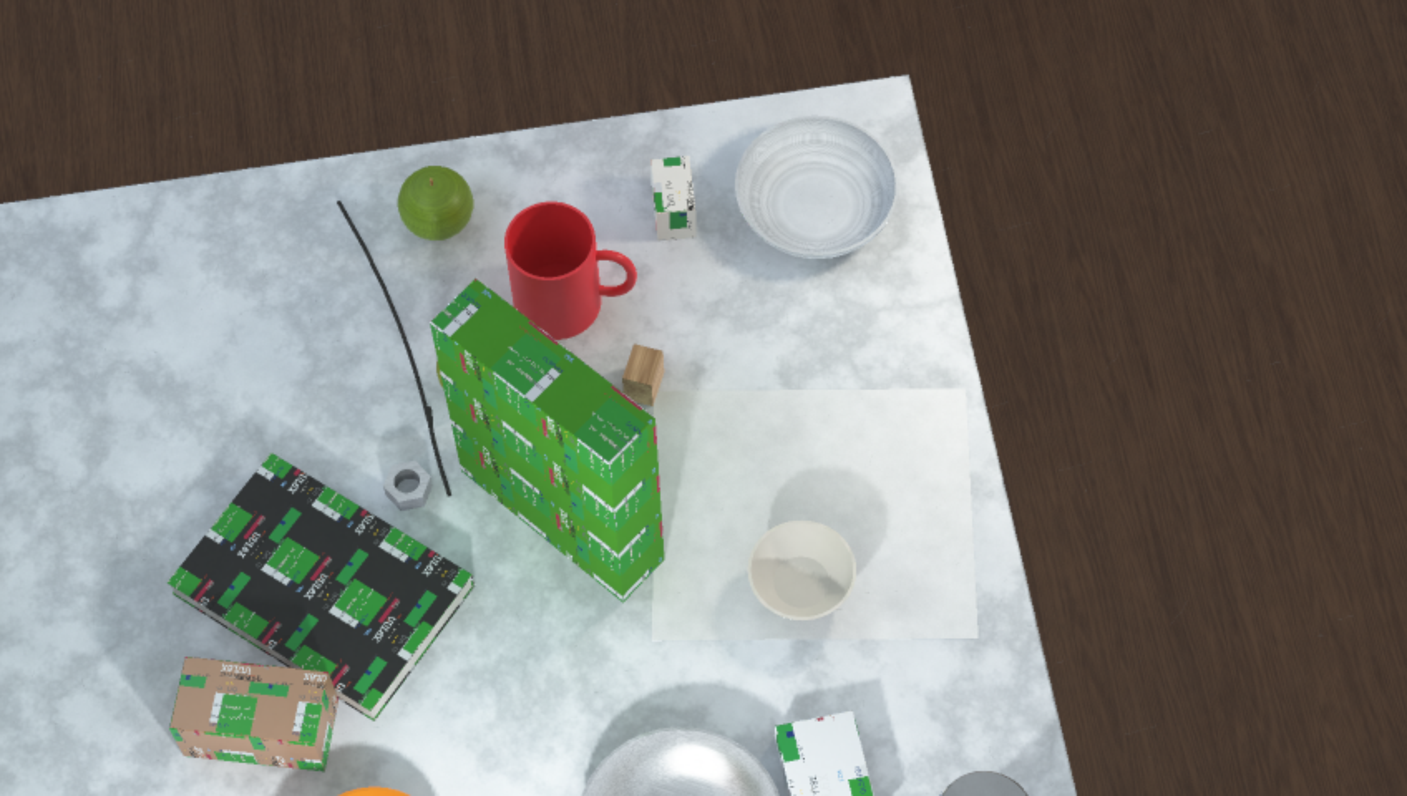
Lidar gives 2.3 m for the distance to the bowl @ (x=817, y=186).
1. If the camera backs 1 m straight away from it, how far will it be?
3.3 m
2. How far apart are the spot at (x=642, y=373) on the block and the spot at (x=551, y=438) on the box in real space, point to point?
0.23 m
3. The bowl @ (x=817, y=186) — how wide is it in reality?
0.13 m
